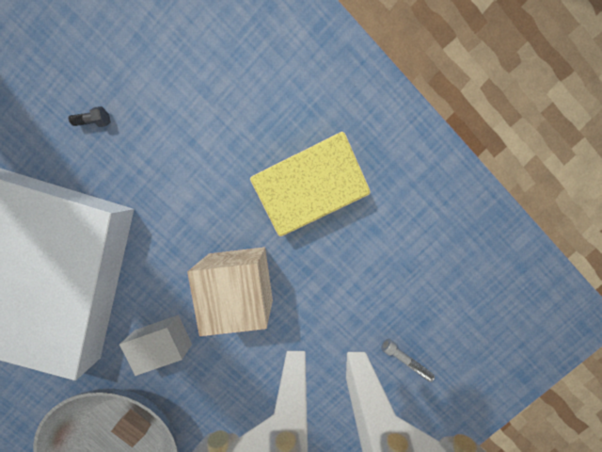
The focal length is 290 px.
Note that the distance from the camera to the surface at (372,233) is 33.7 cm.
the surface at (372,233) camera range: 33.7 cm
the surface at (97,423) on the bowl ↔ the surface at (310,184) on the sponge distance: 40.8 cm
